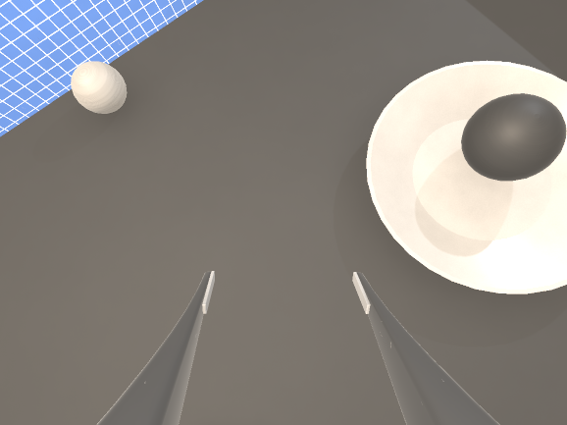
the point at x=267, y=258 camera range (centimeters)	25.1
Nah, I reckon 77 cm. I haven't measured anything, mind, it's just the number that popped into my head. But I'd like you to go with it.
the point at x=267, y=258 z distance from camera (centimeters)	25.1
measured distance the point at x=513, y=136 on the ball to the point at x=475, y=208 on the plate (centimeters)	6
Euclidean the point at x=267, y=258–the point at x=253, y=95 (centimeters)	14.4
